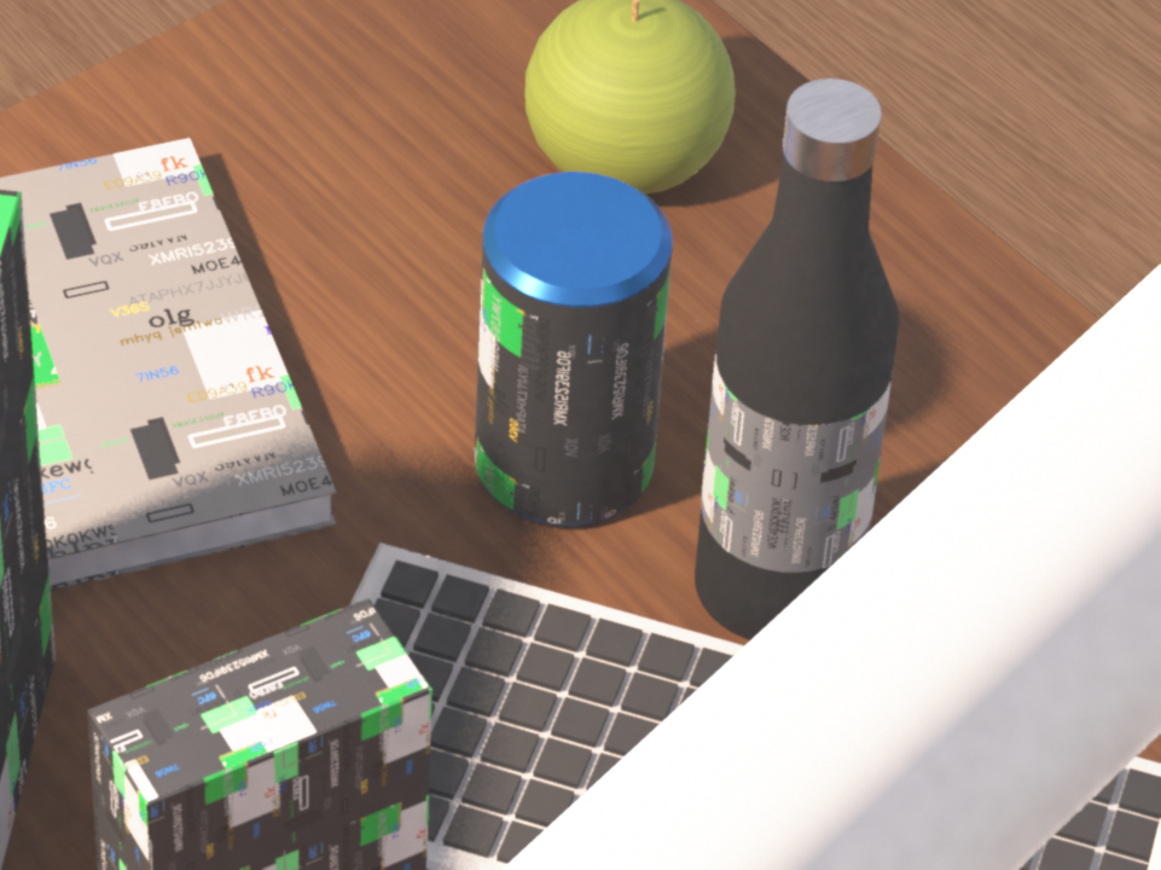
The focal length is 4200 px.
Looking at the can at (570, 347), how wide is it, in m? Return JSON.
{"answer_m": 0.06}
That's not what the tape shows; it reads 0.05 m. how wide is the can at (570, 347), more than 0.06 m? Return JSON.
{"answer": false}
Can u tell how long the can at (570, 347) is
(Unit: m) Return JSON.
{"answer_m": 0.1}
